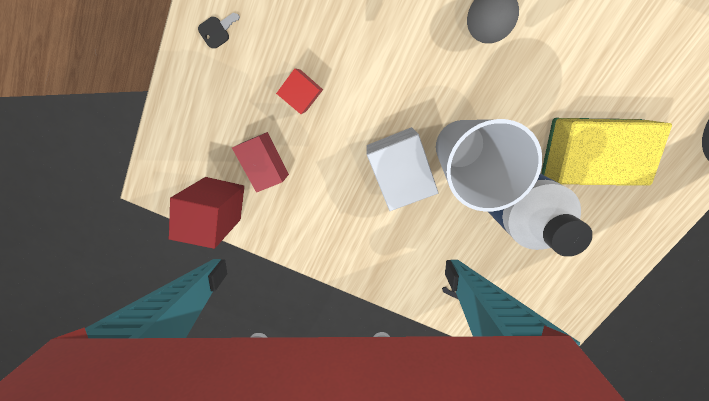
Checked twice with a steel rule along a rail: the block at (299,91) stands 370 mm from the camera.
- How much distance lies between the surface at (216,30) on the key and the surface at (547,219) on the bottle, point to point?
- 423 mm.
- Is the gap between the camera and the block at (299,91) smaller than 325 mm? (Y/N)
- N.
